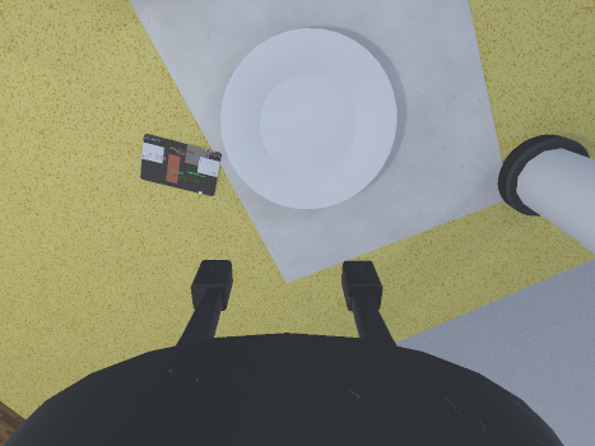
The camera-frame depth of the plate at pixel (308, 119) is 38.4 cm.
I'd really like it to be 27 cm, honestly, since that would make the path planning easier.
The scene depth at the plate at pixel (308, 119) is 38.4 cm.
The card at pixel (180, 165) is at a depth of 40.7 cm.
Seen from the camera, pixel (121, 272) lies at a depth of 47 cm.
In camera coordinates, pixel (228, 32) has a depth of 35.3 cm.
